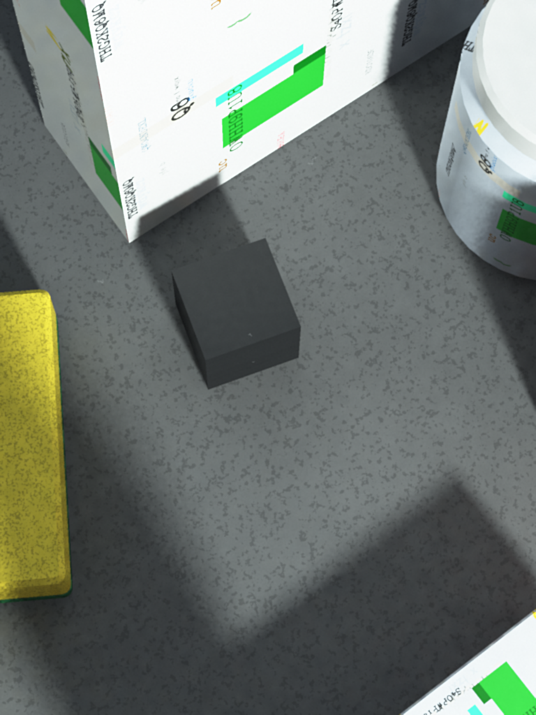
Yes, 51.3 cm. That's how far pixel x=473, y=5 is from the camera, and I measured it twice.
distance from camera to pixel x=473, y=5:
51.3 cm
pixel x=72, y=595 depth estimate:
47.4 cm
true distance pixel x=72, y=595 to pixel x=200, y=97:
13.5 cm
